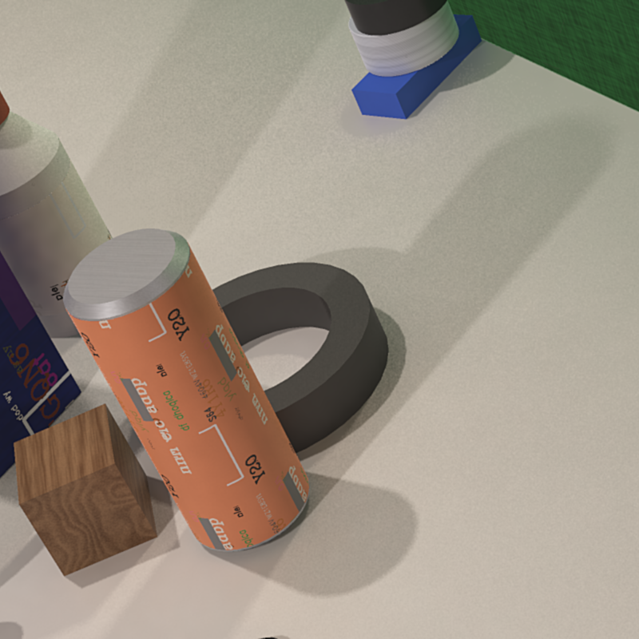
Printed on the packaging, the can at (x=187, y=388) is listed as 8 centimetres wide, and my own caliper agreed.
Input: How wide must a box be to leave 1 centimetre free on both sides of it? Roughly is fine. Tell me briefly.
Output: That would be 10 centimetres.
